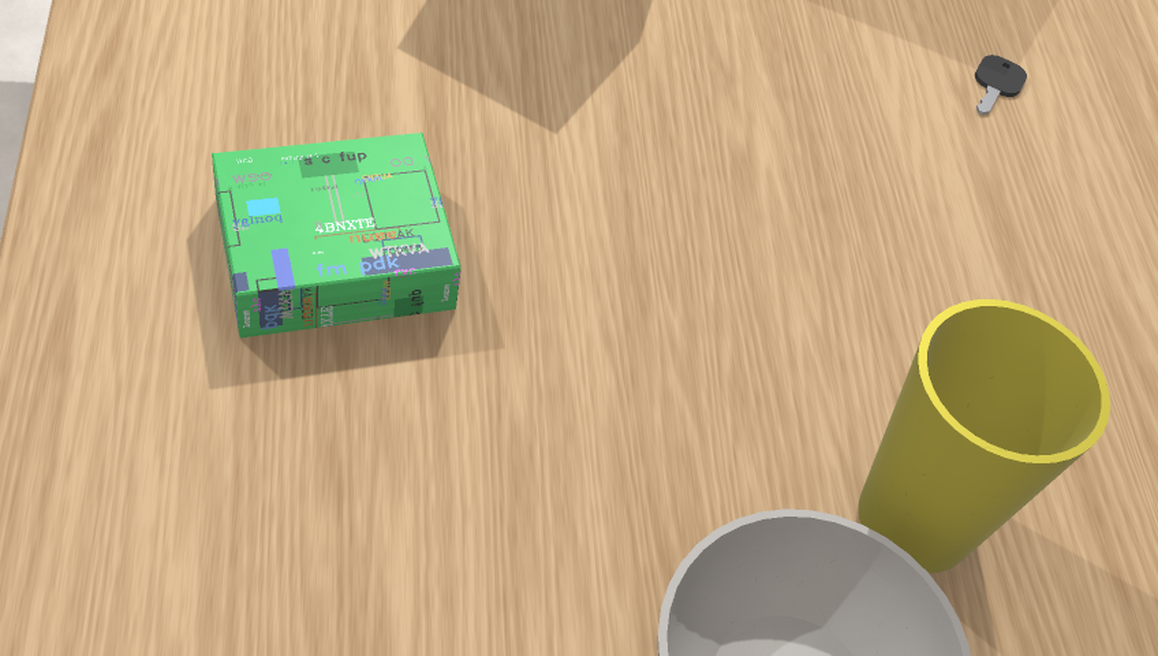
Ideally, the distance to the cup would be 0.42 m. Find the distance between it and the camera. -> Around 0.523 m.
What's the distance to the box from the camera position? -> 0.559 m from the camera.
